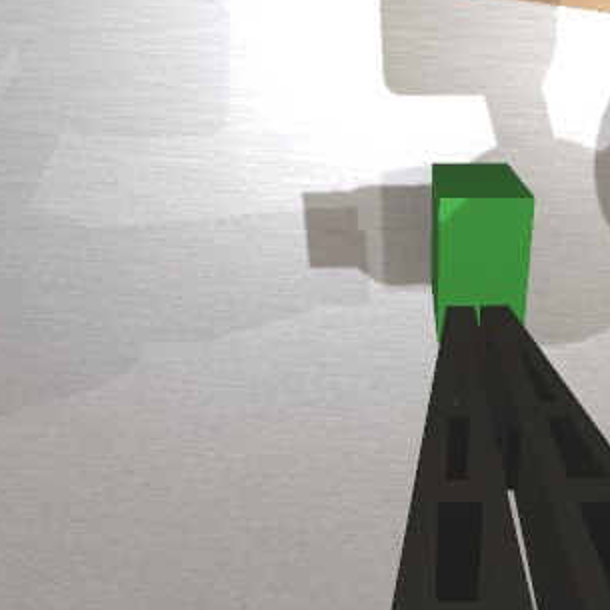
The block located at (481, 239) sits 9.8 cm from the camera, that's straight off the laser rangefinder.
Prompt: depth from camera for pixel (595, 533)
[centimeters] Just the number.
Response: 4.1

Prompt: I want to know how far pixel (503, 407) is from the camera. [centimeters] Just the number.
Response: 5.4

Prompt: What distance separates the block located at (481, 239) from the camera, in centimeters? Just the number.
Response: 9.8

